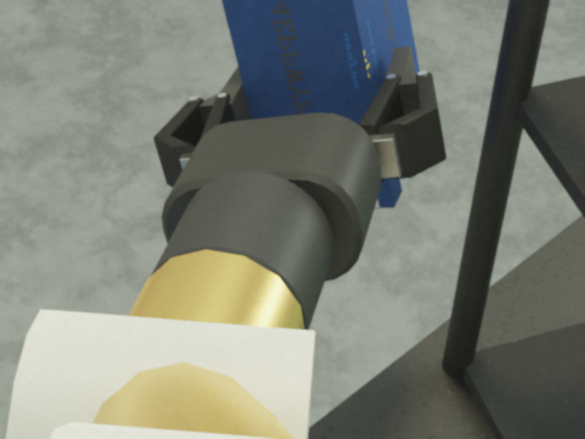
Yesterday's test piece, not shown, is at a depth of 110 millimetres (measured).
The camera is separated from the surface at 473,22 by 2191 millimetres.
